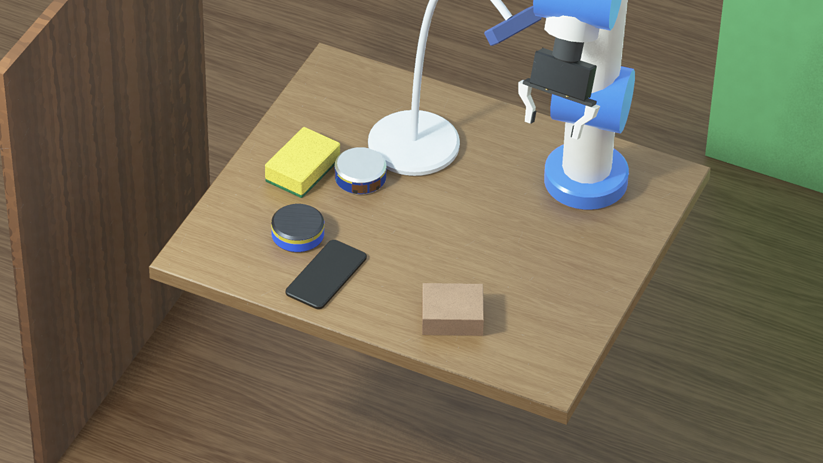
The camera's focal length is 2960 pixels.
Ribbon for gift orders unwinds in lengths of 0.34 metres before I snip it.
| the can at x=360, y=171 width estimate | 0.08 metres |
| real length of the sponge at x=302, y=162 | 0.12 metres |
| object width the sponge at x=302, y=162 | 0.08 metres |
